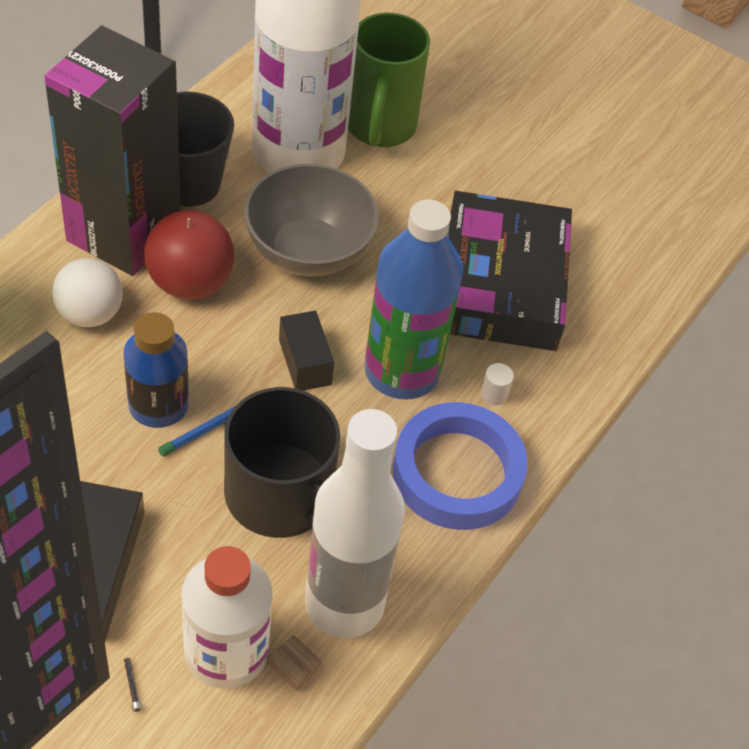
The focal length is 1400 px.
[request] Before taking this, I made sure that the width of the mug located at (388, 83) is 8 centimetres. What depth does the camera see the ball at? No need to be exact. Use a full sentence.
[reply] The ball is at a depth of 142 centimetres.
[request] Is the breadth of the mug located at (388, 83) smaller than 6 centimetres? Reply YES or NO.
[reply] NO
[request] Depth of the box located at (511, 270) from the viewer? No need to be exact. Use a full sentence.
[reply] The range from the camera to the box located at (511, 270) is 151 centimetres.
